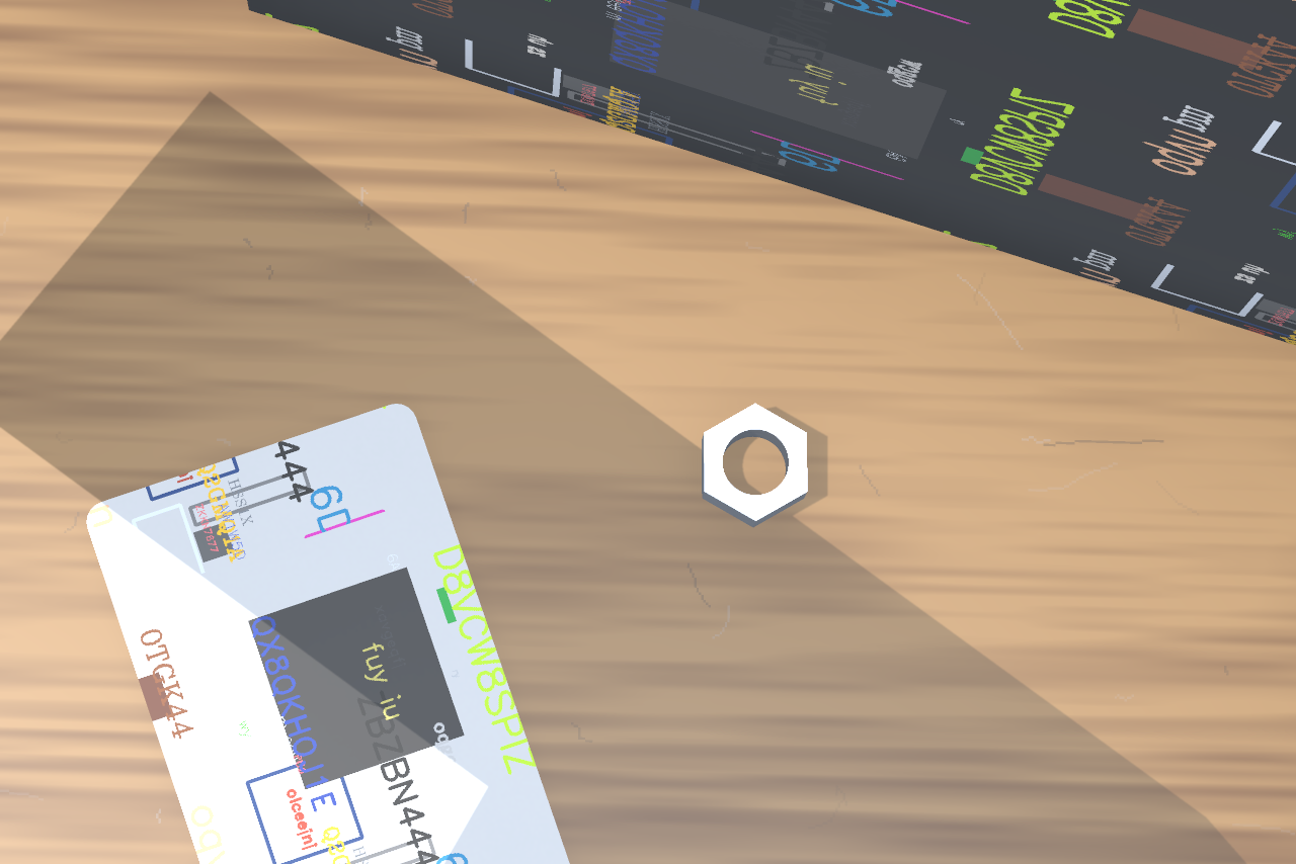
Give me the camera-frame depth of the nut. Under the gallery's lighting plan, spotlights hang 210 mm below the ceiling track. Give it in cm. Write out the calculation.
Actual span ≈ 1.6 cm
Opposite edges: (702, 465), (806, 465)
Span in the image = 806 − 702 = 104 px
Focal length ≈ 5550 px
Depth = focal length × actual span / span in the image = 5550 × 1.6 / 104 = 85.4 cm
